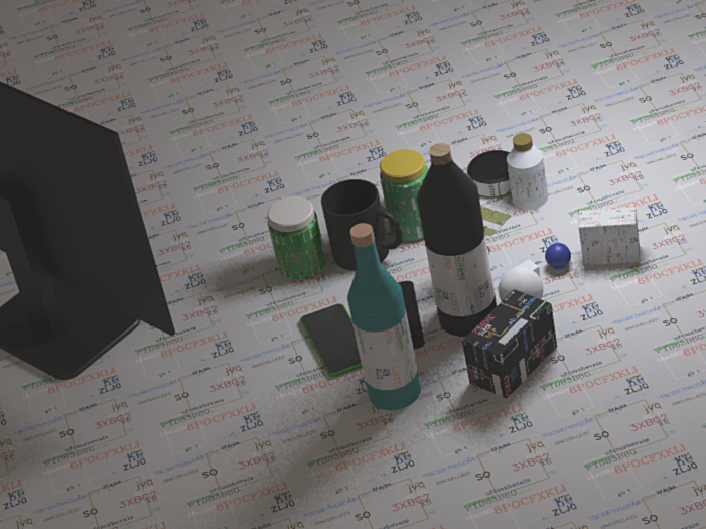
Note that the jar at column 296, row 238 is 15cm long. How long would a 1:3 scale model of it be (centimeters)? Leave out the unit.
5
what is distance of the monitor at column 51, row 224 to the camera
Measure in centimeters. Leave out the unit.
387
